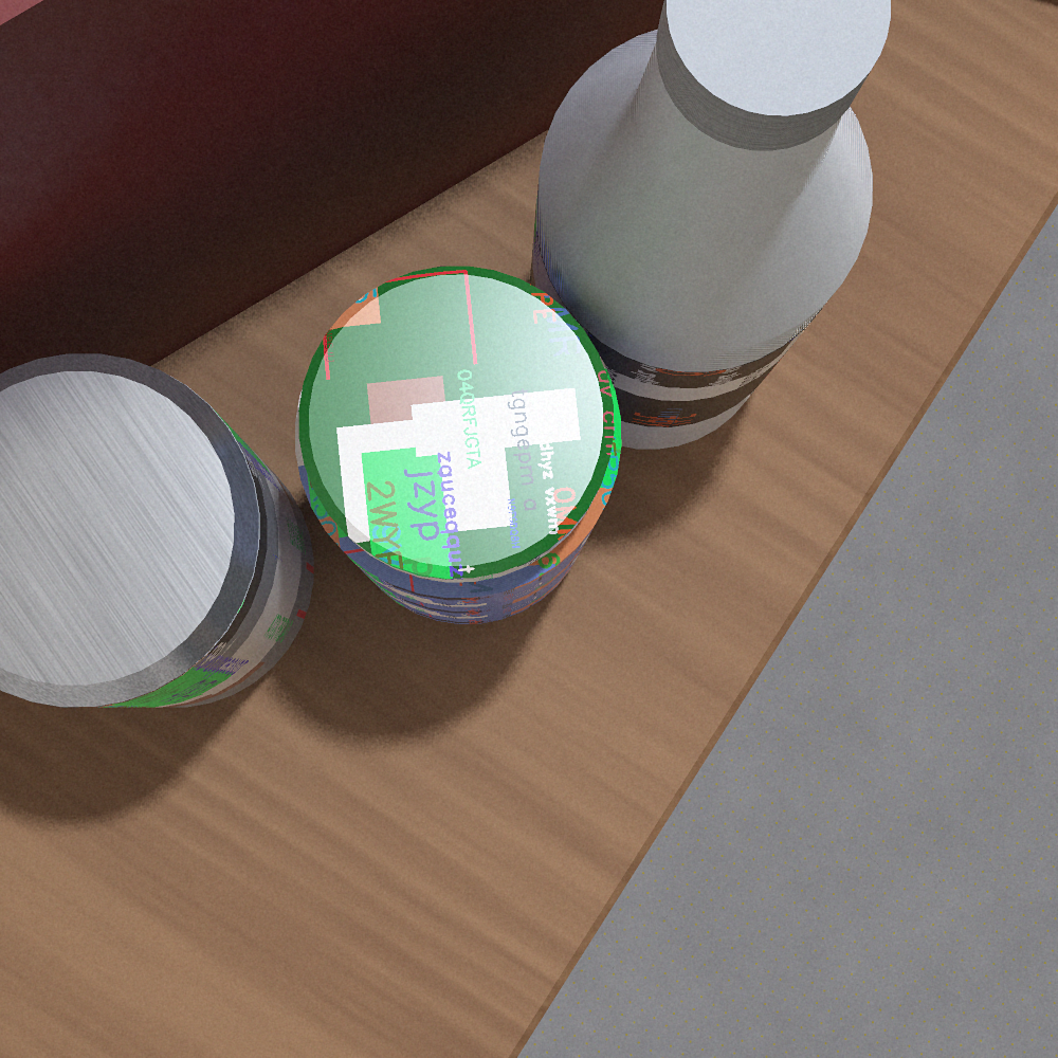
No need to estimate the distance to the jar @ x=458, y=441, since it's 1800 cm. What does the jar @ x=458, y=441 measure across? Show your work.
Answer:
1800 cm can't be right, so I'll go by the picture.
Depth ≈ 36.0 cm
Edges: (312, 359), (598, 518)
Apparent span = sqrt((598 - 312)^2 + (518 - 359)^2) = 327 px
Focal length ≈ 2020 px
Physical span = depth * apparent span / focal length = 36.0 * 327 / 2020 = 5.8 cm
